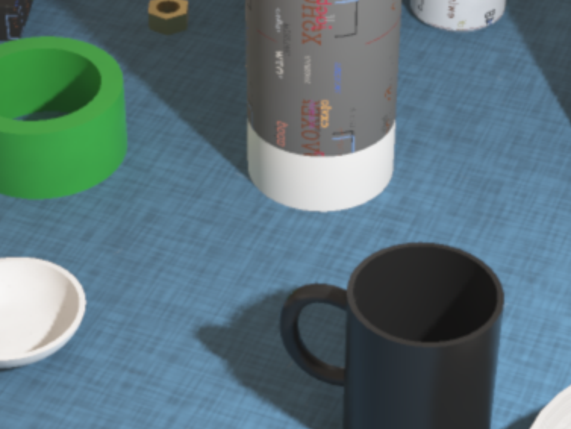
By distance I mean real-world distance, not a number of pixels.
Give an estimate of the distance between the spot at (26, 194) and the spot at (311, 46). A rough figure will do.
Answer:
approx. 8 in
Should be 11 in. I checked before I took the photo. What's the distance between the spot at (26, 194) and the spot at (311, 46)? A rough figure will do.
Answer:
11 in
